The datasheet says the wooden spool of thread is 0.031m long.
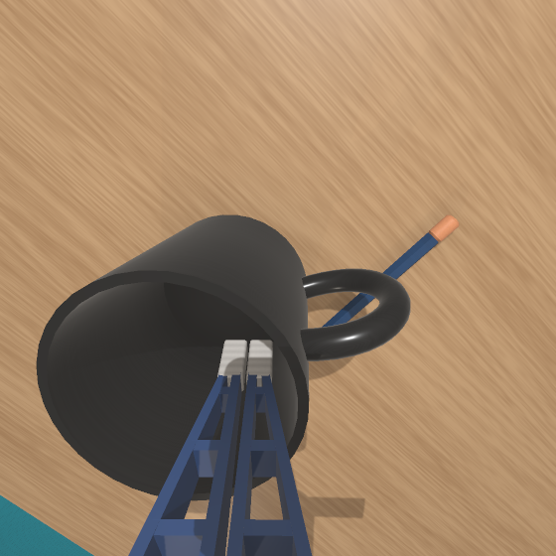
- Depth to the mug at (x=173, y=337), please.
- 0.169m
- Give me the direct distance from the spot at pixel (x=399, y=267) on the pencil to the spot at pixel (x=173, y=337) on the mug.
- 0.116m
